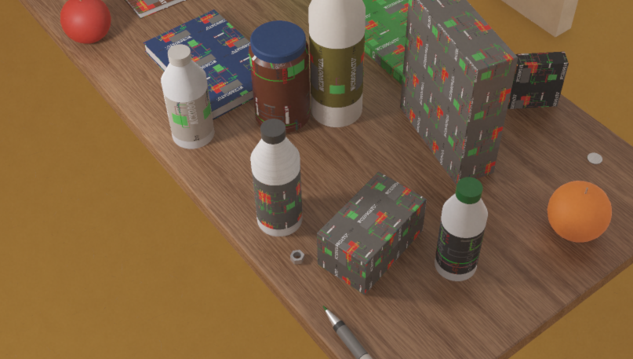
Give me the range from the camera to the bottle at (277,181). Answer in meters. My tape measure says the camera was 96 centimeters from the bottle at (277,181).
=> 0.96 metres.
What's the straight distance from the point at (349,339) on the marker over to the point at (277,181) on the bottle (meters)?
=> 0.188 metres.
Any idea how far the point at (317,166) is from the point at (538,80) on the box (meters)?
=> 0.307 metres.
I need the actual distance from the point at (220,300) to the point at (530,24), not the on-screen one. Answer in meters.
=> 1.262 metres.
